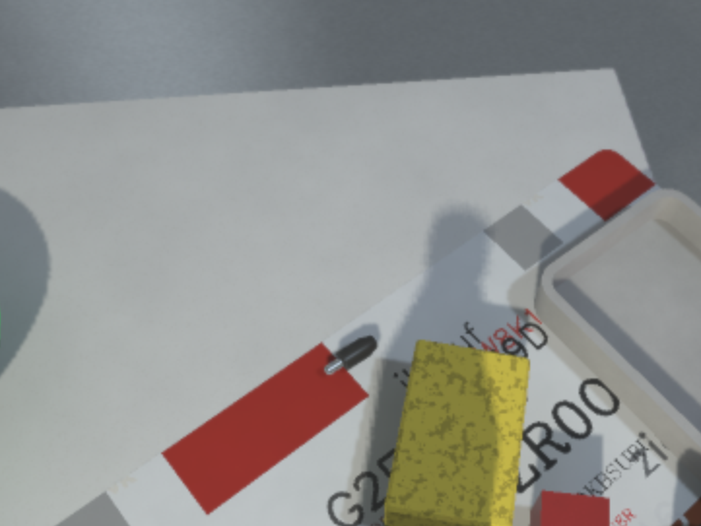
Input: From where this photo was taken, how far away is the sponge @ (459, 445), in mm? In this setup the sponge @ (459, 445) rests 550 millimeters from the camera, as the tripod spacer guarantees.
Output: 550 millimeters
